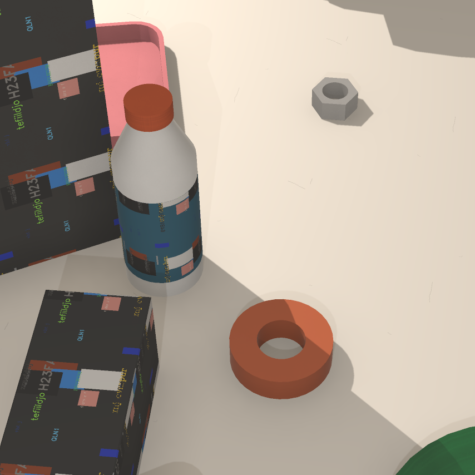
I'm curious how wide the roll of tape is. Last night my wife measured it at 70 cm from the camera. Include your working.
Distance ≈ 70.0 cm (given)
Opposite edges: (229, 349), (332, 349)
Size in pixels = 332 - 229 = 103 px
Focal length ≈ 1160 px
Real size = distance × size in pixels / focal length = 70.0 × 103 / 1160 = 6.2 cm
